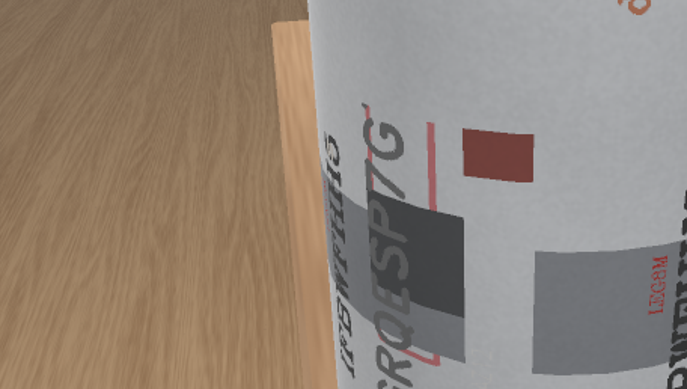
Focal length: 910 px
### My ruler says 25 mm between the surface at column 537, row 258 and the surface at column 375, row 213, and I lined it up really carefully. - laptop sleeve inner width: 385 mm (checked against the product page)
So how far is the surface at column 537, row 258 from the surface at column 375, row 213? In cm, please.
2.5 cm

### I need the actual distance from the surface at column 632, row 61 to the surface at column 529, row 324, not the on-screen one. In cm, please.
about 4 cm

